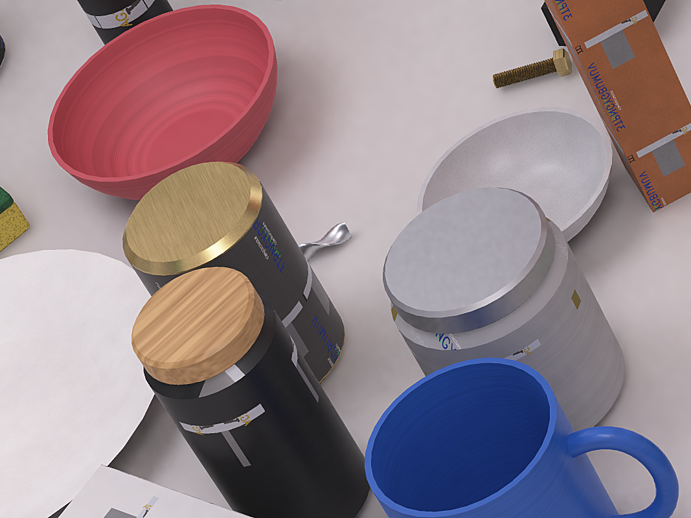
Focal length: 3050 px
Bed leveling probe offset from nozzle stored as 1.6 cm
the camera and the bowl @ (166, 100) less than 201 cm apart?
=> Yes.
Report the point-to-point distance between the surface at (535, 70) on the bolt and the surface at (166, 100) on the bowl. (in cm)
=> Just about 23 cm.
